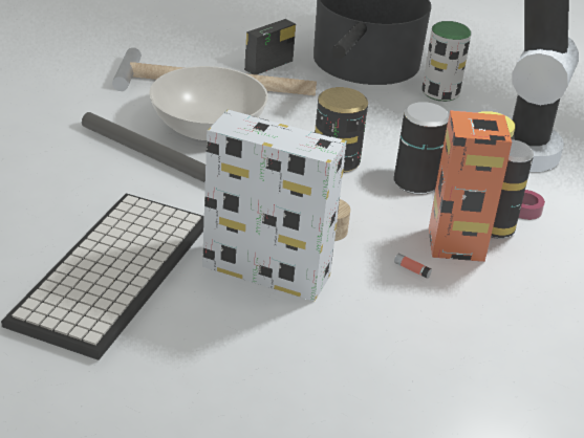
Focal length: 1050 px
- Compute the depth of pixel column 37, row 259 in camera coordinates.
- 4.4 ft
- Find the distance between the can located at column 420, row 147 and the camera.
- 4.9 ft
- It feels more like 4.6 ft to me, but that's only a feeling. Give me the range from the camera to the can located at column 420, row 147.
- 4.9 ft
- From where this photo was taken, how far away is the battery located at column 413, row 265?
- 4.5 ft
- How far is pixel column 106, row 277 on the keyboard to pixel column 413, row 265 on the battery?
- 1.3 ft
